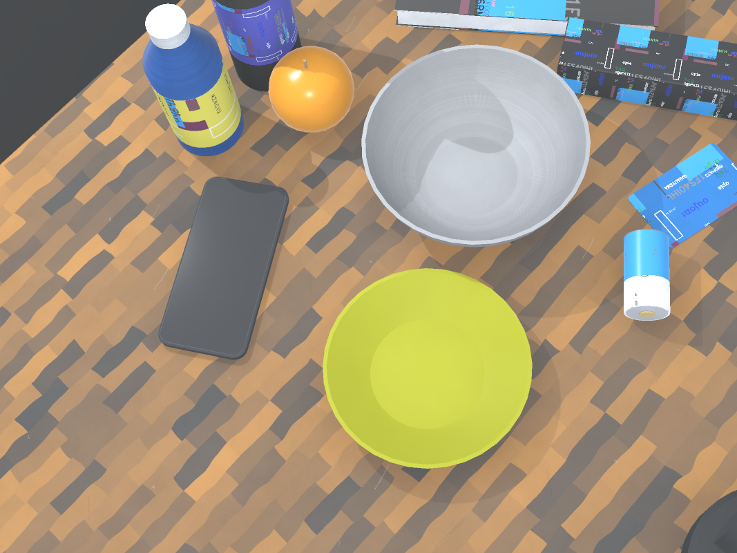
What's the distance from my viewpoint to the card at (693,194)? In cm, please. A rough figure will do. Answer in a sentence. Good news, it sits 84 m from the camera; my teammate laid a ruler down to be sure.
It looks closer to 84 cm, so I'd double-check that 84 m.

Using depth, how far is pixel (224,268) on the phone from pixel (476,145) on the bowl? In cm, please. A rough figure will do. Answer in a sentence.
The distance is about 23 cm.

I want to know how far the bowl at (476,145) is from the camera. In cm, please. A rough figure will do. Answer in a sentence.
I'd say 87 cm.

